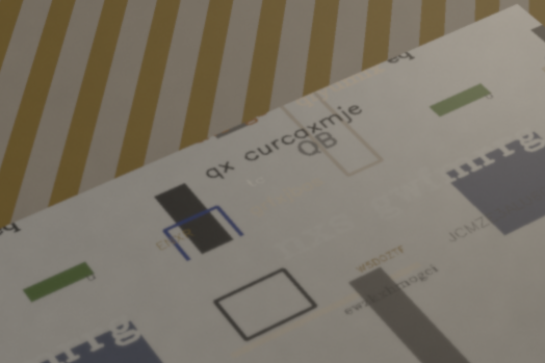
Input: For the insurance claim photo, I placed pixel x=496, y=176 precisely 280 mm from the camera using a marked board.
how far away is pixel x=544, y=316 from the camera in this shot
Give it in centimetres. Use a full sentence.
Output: Along the camera's viewing axis, pixel x=544, y=316 is 25.7 centimeters out.
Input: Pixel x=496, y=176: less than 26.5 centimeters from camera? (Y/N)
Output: N
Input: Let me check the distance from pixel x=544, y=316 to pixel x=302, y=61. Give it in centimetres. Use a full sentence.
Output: The 3D distance between pixel x=544, y=316 and pixel x=302, y=61 comes to 8.7 centimeters.
